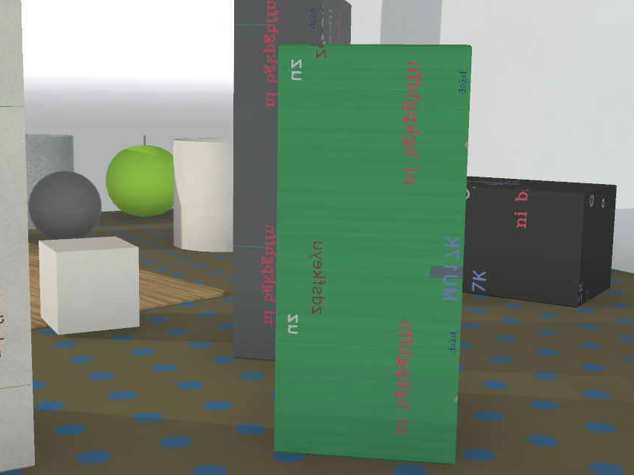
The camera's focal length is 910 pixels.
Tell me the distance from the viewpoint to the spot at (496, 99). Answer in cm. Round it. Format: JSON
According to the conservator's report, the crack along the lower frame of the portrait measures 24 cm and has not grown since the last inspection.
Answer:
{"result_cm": 80}
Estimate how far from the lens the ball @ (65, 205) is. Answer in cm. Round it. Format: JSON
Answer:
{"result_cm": 74}
